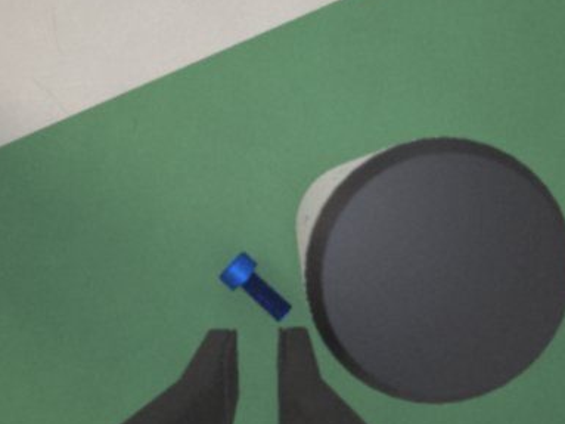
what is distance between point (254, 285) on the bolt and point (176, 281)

~4.5 centimeters.

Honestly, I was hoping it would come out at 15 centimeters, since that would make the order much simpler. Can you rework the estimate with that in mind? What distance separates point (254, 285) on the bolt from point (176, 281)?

~4.5 centimeters.

